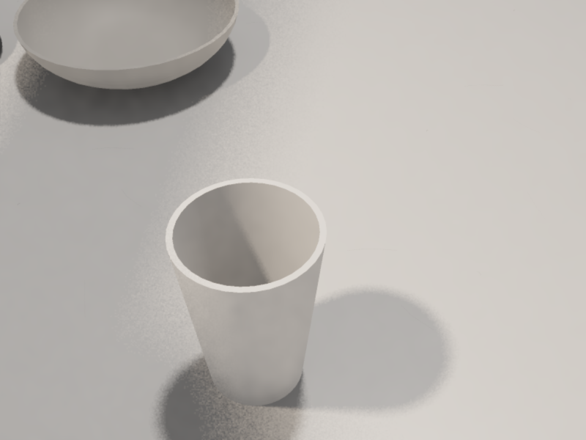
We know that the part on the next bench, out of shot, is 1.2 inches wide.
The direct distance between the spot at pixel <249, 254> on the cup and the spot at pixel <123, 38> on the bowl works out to 13 inches.
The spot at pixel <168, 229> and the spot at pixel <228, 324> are 2 inches apart.
